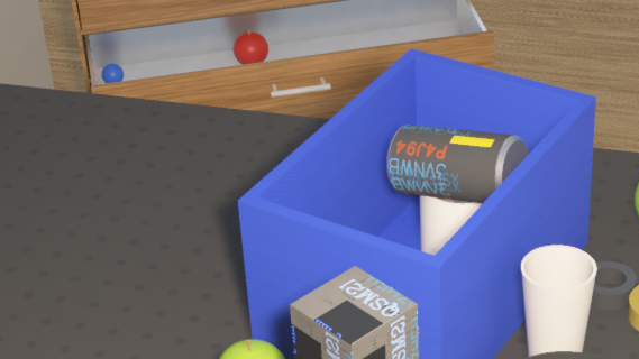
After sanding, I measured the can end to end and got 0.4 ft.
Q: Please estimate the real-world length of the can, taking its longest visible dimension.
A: 0.4 ft
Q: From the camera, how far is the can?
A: 4.7 ft
